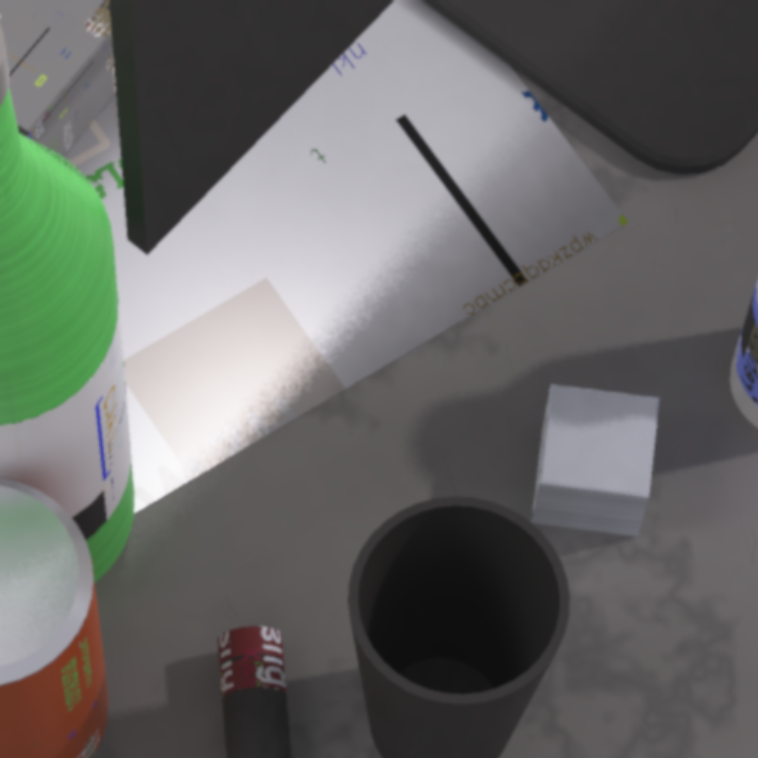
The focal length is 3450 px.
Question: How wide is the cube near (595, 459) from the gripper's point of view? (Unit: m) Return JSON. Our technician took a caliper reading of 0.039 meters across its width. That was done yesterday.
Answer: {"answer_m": 0.039}

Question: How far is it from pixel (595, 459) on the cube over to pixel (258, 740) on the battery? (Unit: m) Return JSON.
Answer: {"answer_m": 0.155}

